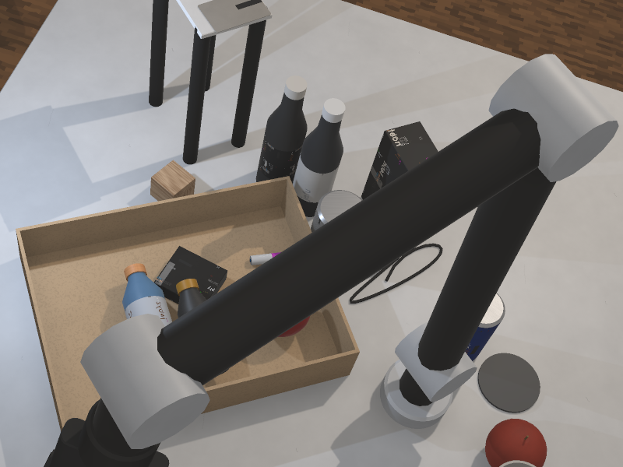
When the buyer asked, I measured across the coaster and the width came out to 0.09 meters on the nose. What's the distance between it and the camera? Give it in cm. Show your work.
Physical size ~ 9.0 cm (given)
Endpoints: (484, 363), (533, 402)
Size in the image = sqrt((533 - 484)**2 + (402 - 363)**2) = 63 px
Focal length ~ 1010 px
Depth = focal length * physical size / size in the image = 1010 * 9.0 / 63 = 144.3 cm
